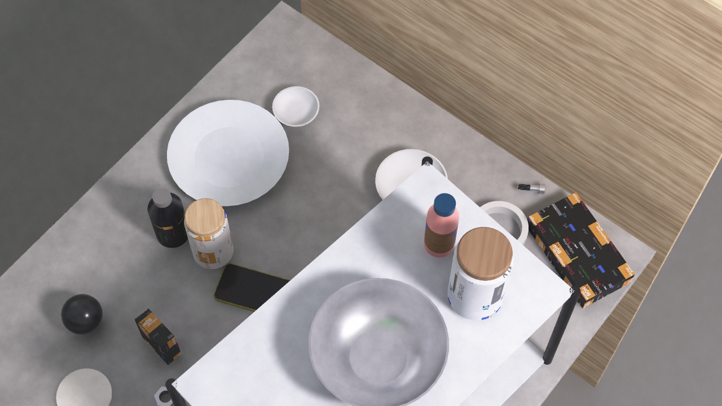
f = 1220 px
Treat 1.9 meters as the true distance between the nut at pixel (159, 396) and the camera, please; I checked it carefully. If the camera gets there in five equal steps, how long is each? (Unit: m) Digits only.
0.38
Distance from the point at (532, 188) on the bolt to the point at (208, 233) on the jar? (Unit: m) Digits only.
0.56
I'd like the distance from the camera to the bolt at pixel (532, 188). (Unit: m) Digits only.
2.07
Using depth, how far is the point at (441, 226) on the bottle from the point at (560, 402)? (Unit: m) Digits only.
1.28
